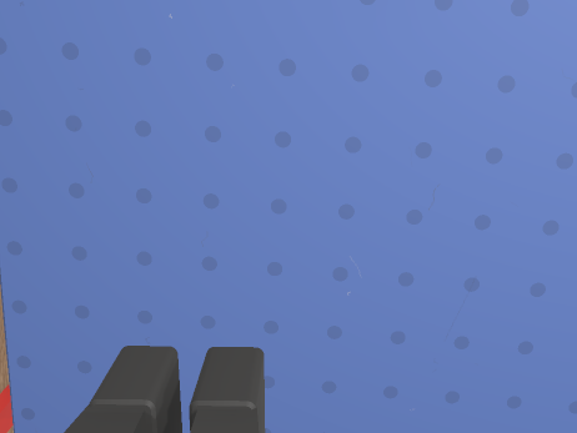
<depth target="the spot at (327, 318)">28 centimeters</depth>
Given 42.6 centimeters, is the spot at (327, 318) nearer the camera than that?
yes

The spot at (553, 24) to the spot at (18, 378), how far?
roughly 29.4 centimeters

